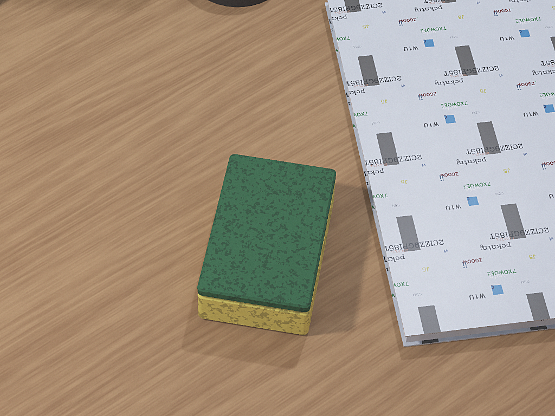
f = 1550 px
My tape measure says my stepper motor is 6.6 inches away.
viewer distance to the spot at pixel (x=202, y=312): 31.8 inches.
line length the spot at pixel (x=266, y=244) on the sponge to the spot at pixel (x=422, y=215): 3.6 inches.
